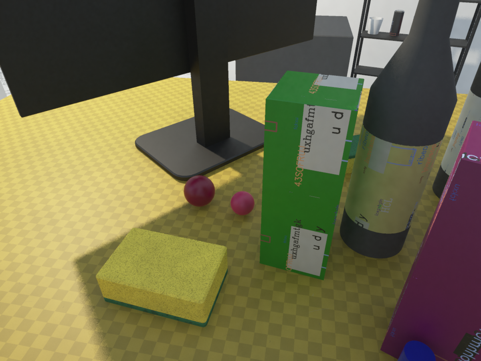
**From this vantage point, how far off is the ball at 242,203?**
45.1 cm.

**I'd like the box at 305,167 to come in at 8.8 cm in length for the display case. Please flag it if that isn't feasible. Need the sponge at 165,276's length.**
11.8 cm.

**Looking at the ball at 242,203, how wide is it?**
3.1 cm.

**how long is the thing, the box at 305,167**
21 cm.

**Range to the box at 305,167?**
31 cm.

